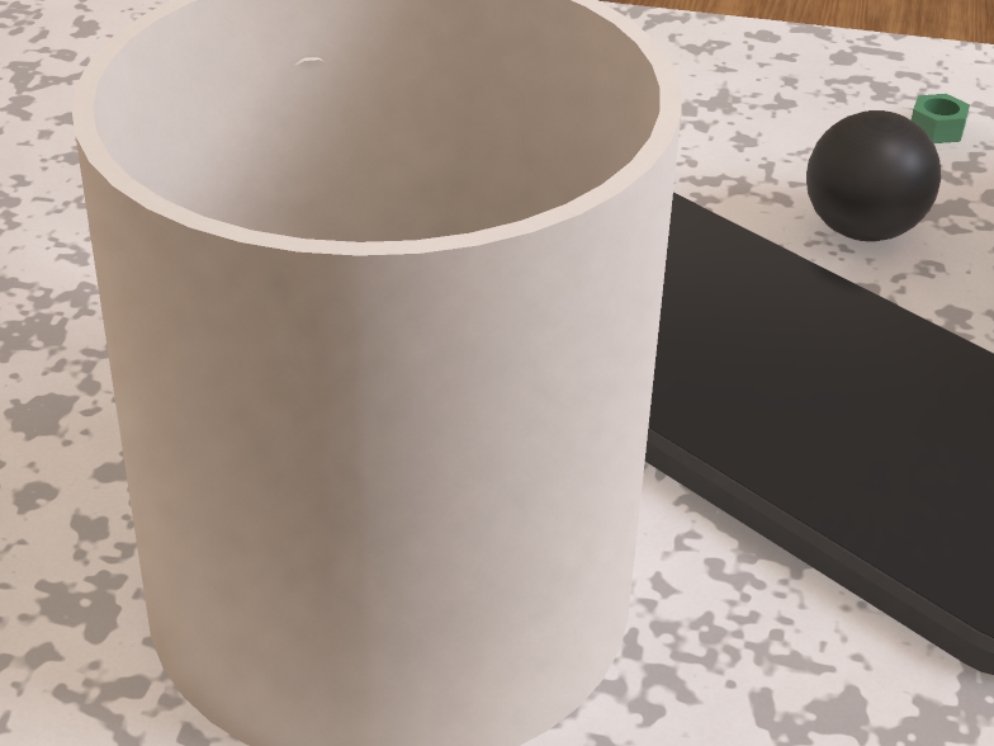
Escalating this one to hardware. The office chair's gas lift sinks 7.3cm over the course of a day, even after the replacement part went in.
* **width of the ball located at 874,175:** 2.9cm.
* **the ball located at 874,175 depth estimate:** 37cm.
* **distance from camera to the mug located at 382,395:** 22.3cm.
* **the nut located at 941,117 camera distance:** 42cm.
